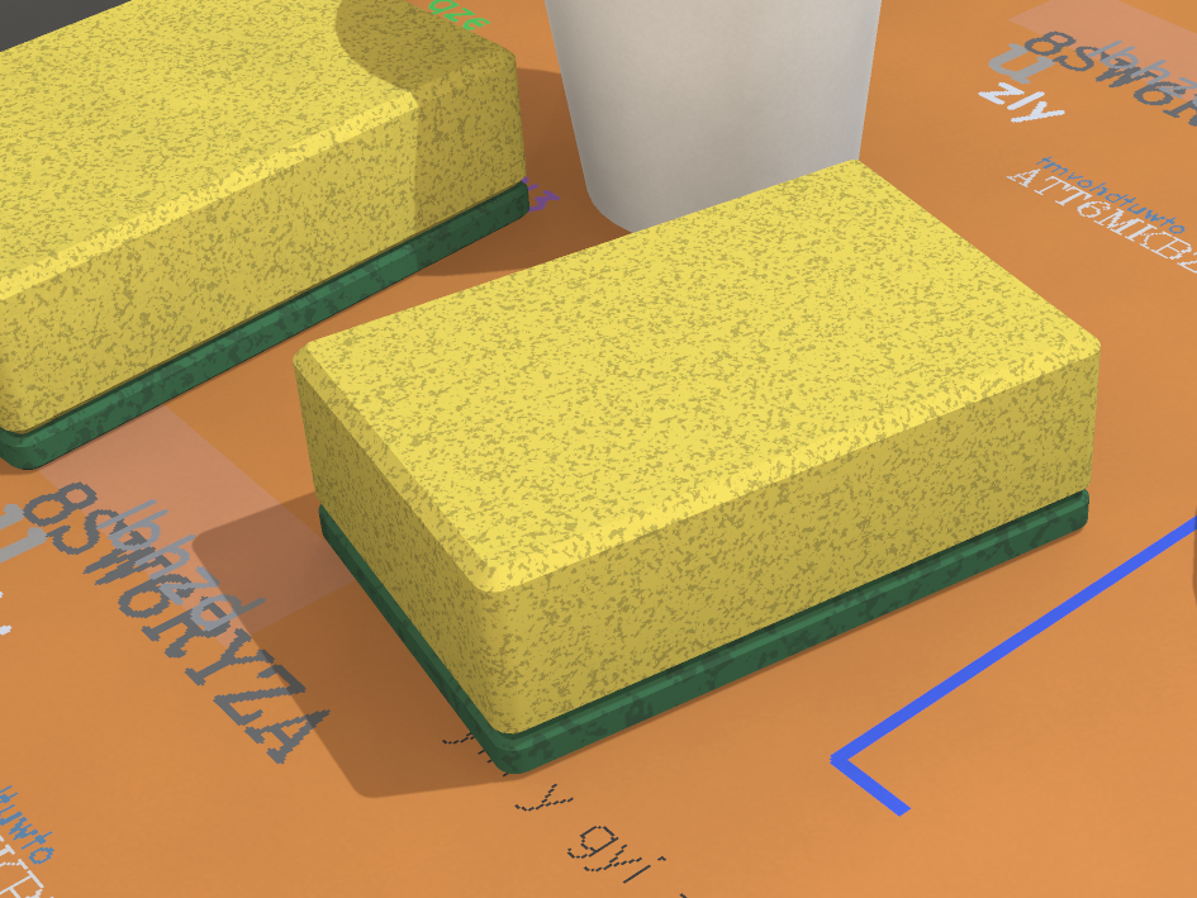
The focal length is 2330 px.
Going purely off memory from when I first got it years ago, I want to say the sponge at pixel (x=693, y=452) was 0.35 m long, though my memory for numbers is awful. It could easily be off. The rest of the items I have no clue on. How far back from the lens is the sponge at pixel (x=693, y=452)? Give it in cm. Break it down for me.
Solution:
Physical span ≈ 10.0 cm
Opposite edges: (359, 583), (1029, 288)
Span in the image = √((1029 − 359)² + (583 − 288)²) = 732 px
Depth = focal length × physical span ÷ span in the image = 2330 × 10.0 ÷ 732 = 31.8 cm
